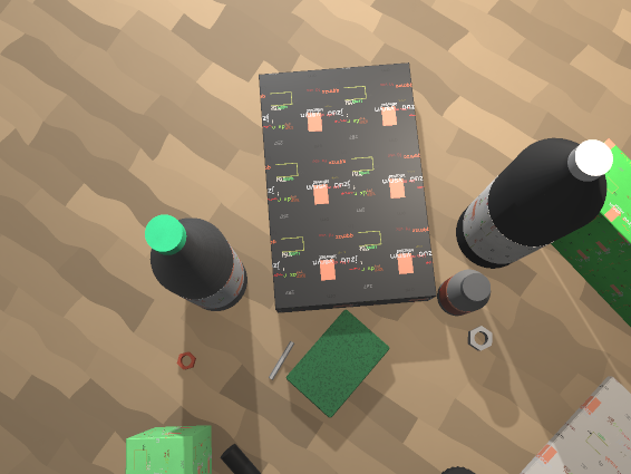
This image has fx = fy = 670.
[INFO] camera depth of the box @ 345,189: 789 mm
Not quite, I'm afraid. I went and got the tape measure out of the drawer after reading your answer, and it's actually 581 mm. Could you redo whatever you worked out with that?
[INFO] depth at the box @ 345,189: 581 mm
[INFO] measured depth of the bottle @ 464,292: 530 mm
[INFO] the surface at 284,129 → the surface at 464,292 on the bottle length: 209 mm
